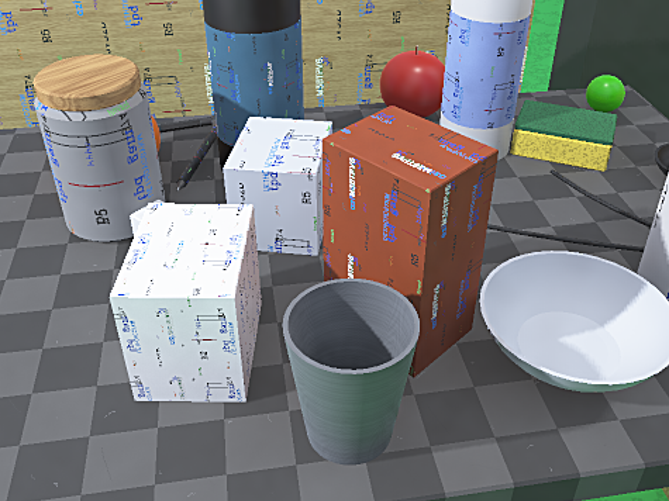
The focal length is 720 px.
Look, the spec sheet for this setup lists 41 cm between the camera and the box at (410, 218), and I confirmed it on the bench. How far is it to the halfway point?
It works out to 20.5 cm.
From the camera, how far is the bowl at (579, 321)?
The depth is 51.6 cm.
